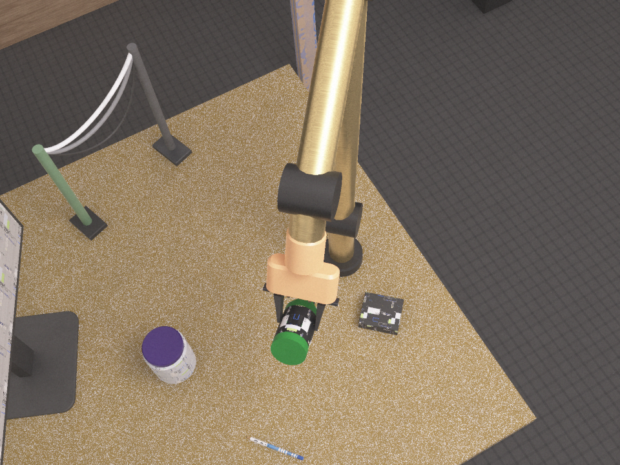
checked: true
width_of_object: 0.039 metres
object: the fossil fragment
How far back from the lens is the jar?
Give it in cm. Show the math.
Real size ≈ 8.6 cm
Edges: (151, 369), (186, 340)
Apparent size = √((186 - 151)² + (369 - 340)²) = 45 px
Focal length ≈ 720 px
Distance = focal length · real size / apparent size = 720 · 8.6 / 45 = 137.6 cm
